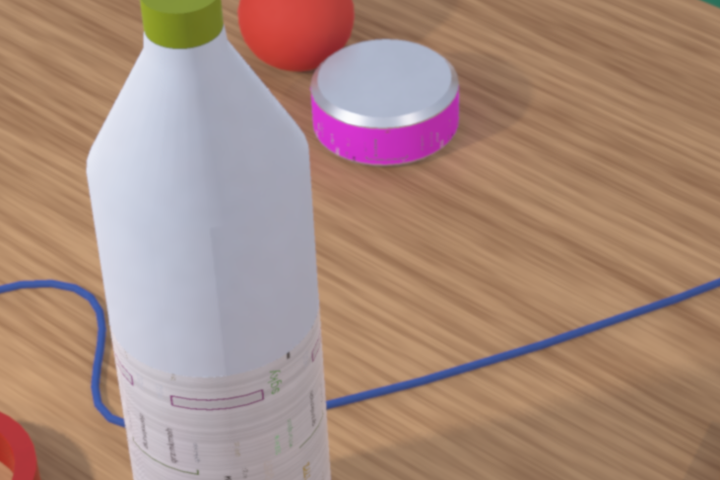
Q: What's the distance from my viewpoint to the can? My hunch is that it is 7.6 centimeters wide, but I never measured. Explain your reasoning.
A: Actual span ≈ 8.3 cm
Opposite edges: (312, 102), (458, 102)
Span in pixels = 458 - 312 = 146 px
Focal length ≈ 2130 px
Depth = focal length × actual span / span in pixels = 2130 × 8.3 / 146 = 121.1 cm
